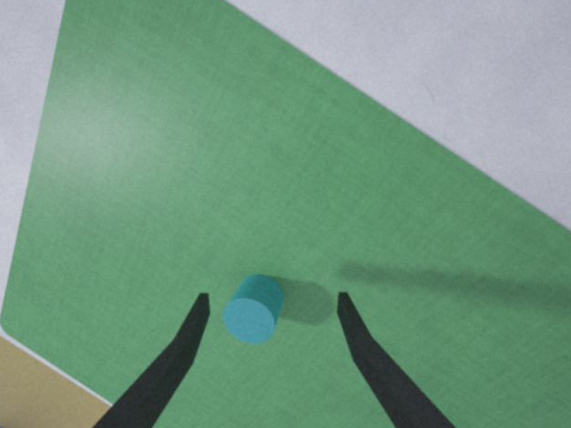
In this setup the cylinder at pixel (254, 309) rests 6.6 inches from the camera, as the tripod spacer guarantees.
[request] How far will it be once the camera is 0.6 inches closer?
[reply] 6 inches
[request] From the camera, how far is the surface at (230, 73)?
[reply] about 6.1 inches
